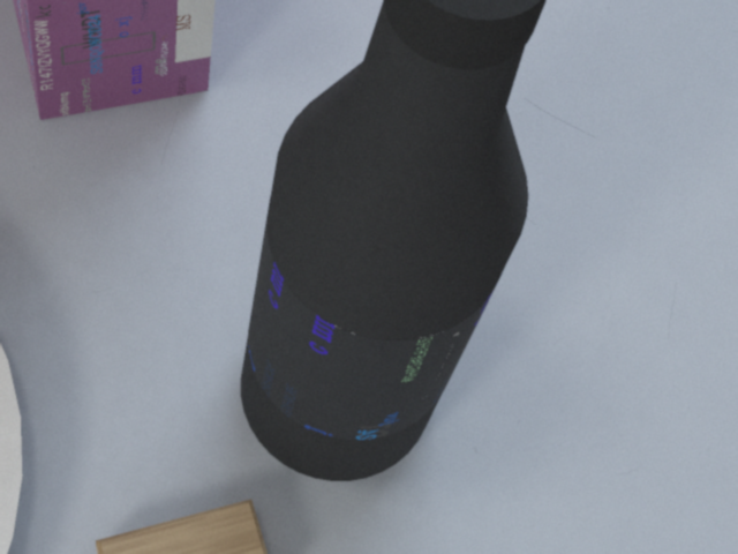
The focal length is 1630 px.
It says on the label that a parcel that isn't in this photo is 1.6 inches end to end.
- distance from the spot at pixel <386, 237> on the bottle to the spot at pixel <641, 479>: 7.3 inches
